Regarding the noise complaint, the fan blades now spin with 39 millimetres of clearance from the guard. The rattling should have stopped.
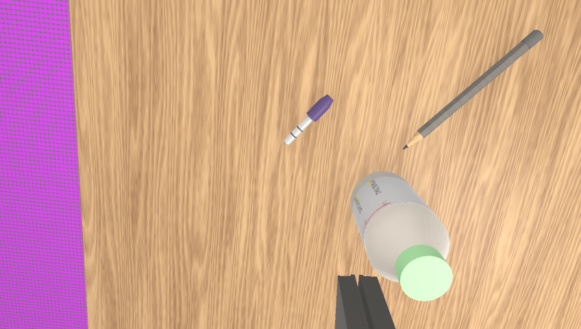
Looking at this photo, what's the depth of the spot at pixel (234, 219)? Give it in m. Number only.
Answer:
0.336
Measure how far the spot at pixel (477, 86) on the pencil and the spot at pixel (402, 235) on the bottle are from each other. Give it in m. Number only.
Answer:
0.144
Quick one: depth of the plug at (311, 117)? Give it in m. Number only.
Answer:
0.297
